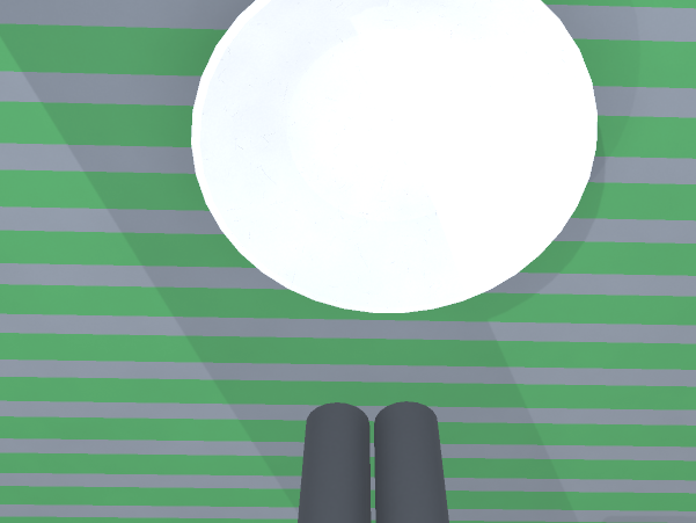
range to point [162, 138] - 27.7 cm.
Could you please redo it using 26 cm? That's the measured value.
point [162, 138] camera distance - 26 cm.
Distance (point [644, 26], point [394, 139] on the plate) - 9 cm.
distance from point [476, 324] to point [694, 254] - 9.2 cm.
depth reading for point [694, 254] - 28.7 cm.
